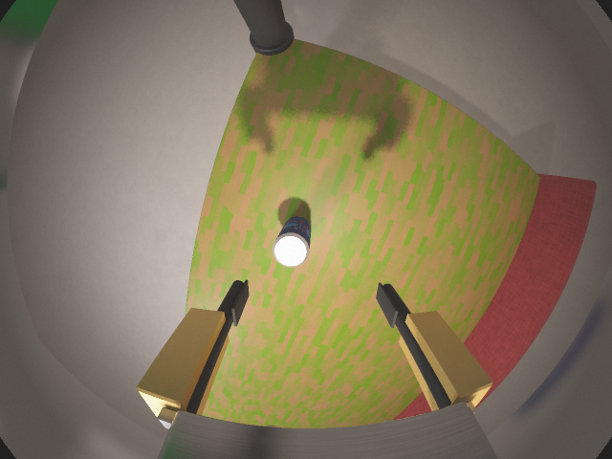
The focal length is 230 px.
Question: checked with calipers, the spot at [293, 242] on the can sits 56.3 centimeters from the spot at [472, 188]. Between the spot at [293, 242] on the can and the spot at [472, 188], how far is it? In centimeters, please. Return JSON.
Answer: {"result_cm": 56.3}

